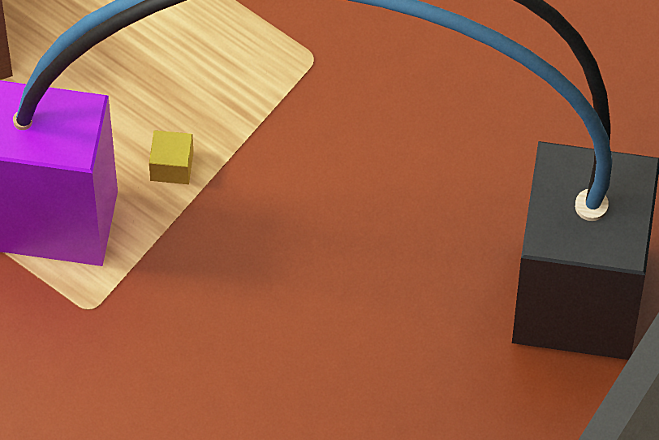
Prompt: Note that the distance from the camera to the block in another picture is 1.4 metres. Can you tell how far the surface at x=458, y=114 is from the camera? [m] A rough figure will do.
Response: 3

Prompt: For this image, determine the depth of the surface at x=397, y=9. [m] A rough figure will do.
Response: 2.6

